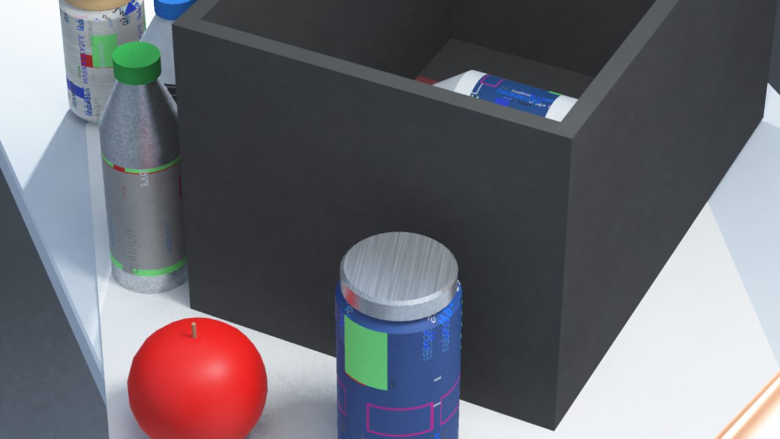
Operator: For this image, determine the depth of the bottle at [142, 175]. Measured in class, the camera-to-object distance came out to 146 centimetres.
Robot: 146 centimetres.
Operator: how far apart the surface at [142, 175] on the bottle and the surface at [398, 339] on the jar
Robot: 25 centimetres.
